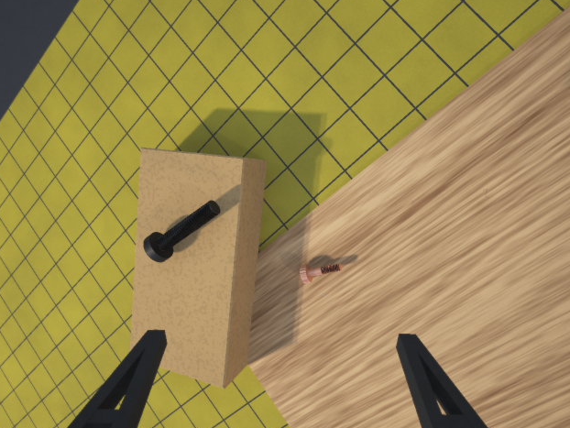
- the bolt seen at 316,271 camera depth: 19 centimetres
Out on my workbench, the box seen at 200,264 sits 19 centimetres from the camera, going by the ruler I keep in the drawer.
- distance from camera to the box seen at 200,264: 19 centimetres
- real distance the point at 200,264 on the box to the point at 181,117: 8.9 centimetres
